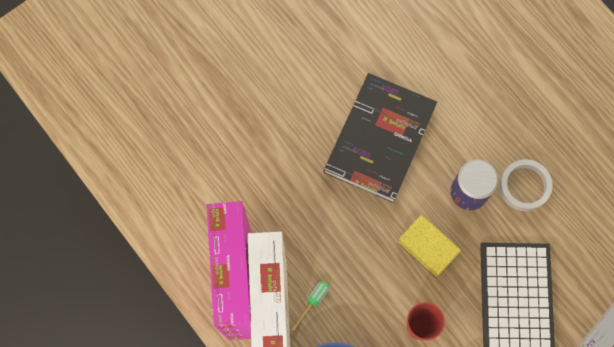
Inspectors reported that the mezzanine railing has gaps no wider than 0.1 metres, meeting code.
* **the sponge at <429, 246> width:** 0.1 metres
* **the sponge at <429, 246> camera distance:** 1.8 metres
